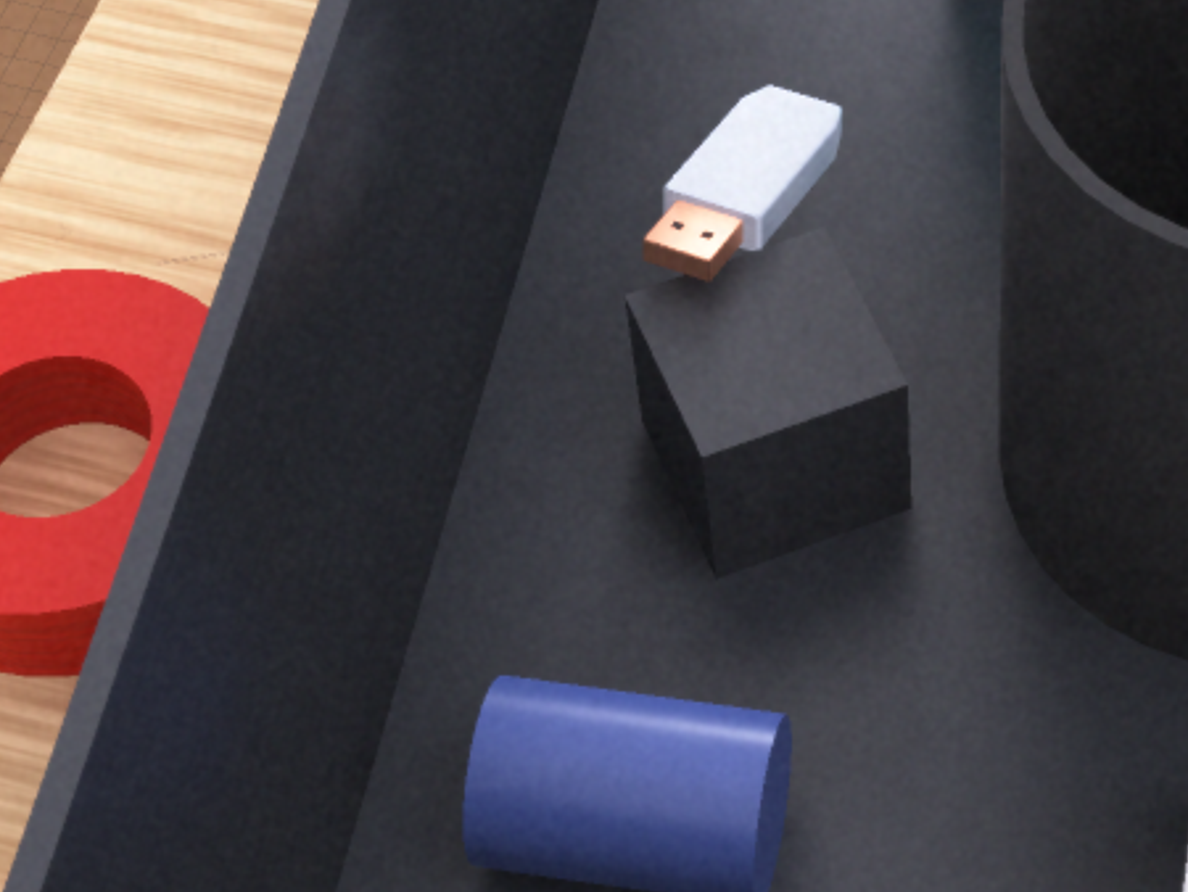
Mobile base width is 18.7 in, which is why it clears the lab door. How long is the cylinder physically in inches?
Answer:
1.9 in
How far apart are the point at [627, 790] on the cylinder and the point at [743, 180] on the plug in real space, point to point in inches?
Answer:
4.2 in
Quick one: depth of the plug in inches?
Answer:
22.2 in
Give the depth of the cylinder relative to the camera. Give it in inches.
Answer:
20.2 in
